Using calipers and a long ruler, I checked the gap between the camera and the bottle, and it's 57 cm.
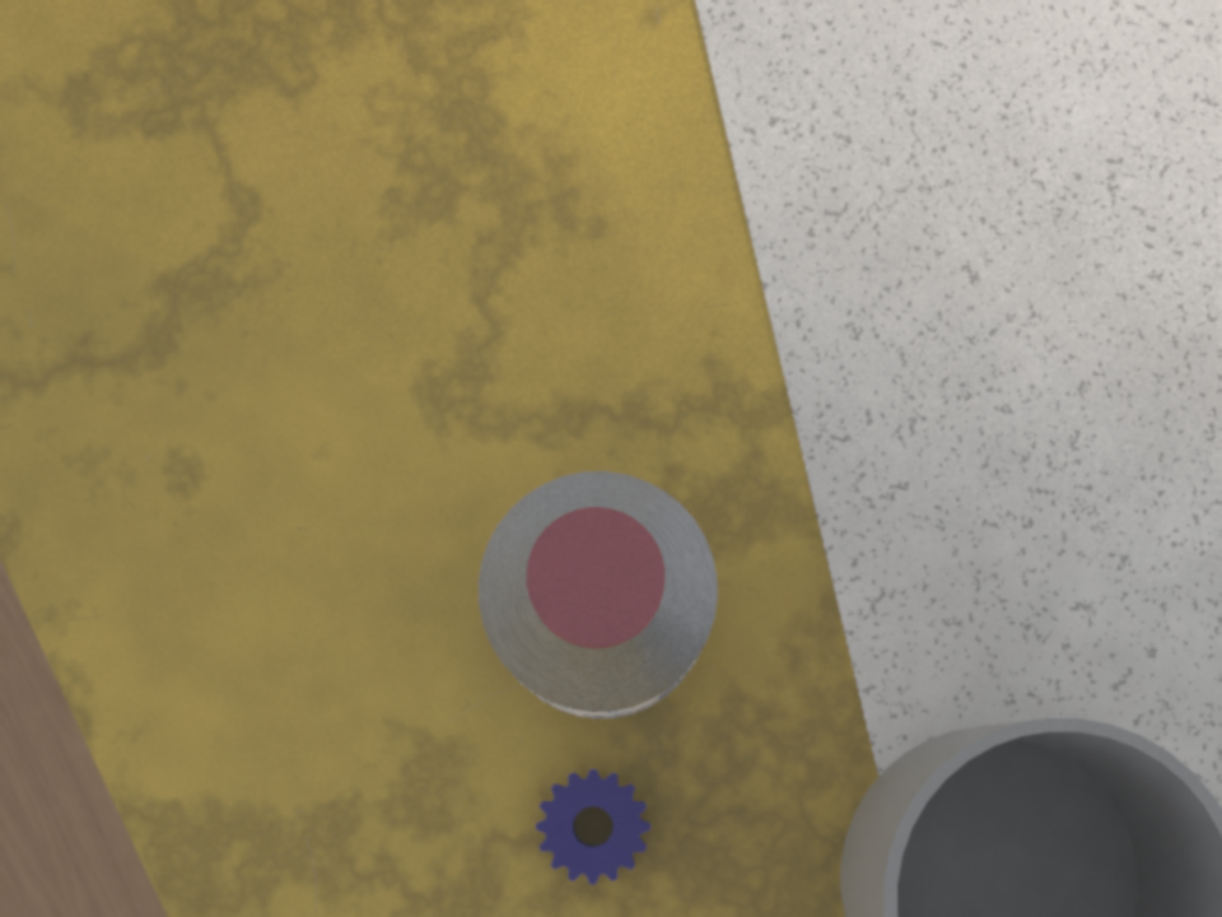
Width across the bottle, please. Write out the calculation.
Distance = 57.0 cm (your figure)
Opposite edges: (504, 516), (690, 665)
Size in the image = √((690 - 504)² + (665 - 516)²) = 238 px
Focal length ≈ 2480 px
Real size = distance × size in the image / focal length = 57.0 × 238 / 2480 = 5.5 cm
